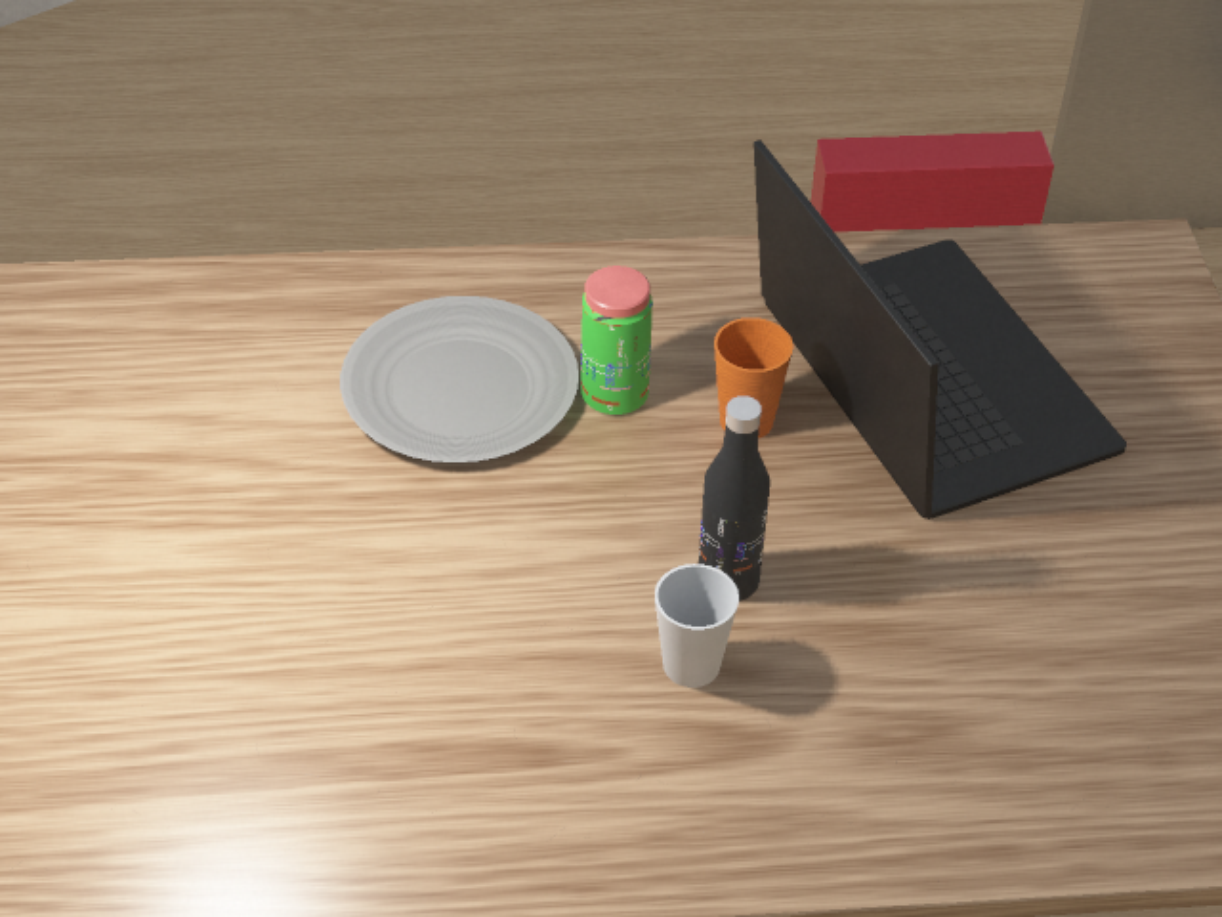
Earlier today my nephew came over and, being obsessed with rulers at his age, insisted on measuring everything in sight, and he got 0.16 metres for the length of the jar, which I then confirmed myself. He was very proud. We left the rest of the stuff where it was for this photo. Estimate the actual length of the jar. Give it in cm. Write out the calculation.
True size = 16.0 cm (as stated)
No estimate is needed, so the answer is 16.0 cm.
